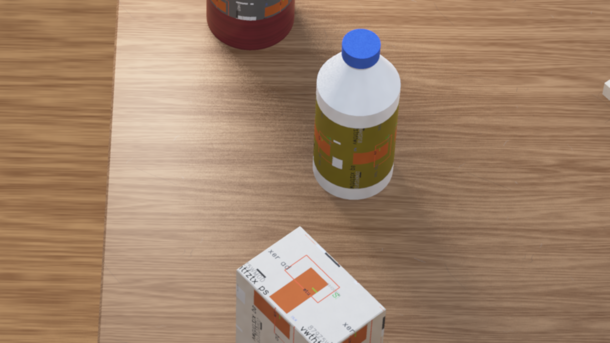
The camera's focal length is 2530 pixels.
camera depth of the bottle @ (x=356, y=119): 2 metres
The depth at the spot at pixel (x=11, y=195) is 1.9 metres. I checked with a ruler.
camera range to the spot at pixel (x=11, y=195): 1.9 metres
